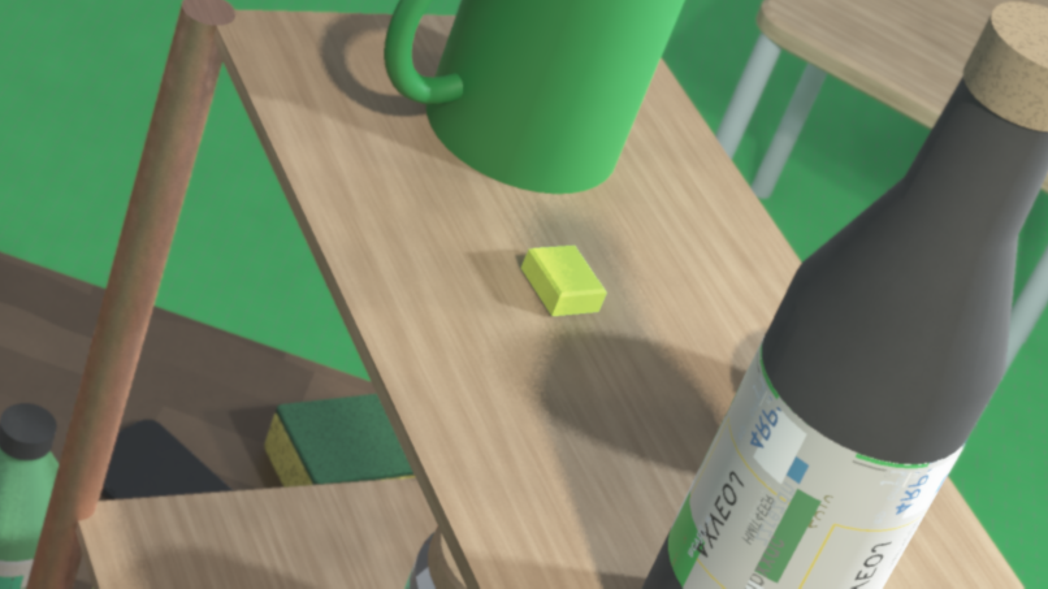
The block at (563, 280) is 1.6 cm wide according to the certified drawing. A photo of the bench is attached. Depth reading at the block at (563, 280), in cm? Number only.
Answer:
61.4
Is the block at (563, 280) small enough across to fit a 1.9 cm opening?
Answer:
yes
